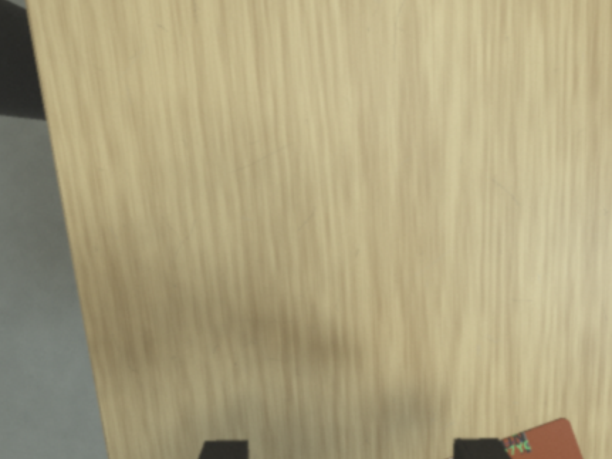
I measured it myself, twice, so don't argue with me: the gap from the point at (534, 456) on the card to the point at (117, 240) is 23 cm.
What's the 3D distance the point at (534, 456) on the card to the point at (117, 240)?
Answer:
23 cm
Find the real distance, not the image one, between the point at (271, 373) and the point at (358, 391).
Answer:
4.4 cm
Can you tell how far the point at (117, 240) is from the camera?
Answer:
20.9 cm
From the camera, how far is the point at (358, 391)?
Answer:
22 cm
